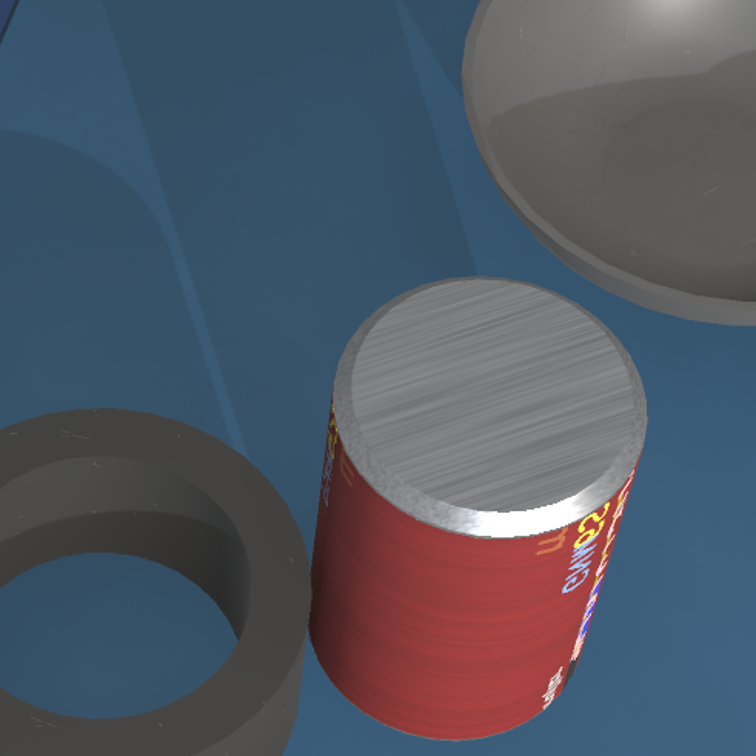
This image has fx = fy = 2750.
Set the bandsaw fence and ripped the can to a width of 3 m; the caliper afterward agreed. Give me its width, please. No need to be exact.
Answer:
Roughly 3 inches. The 3 m figure must have the wrong number or unit.
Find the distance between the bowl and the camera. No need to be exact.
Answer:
Around 32 inches.
